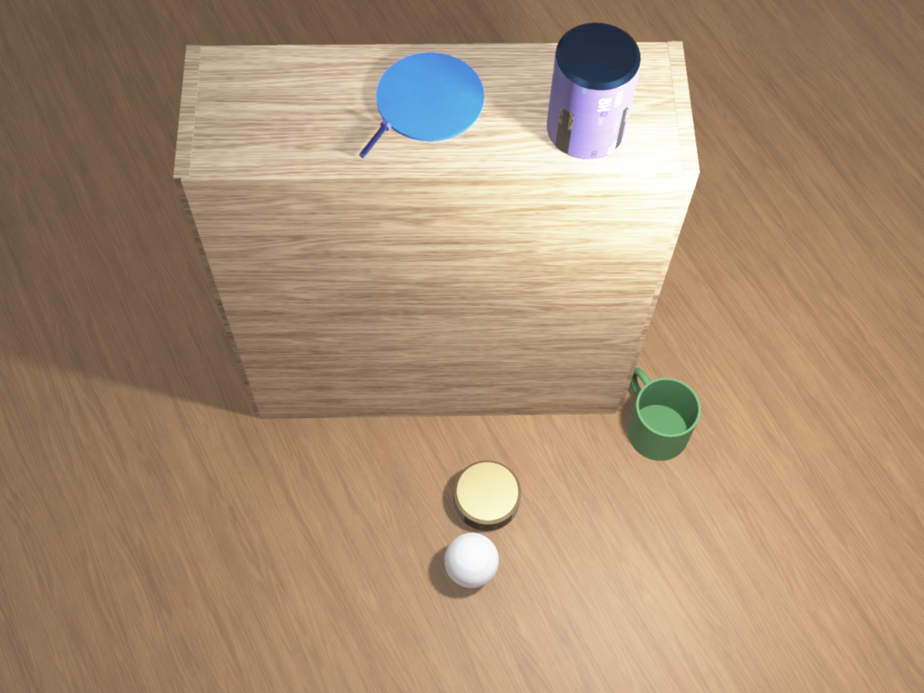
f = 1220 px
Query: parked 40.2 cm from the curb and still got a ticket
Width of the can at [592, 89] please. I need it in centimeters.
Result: 7.2 centimeters
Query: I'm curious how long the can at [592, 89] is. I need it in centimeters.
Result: 12.5 centimeters
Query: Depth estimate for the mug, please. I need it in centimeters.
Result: 162.4 centimeters
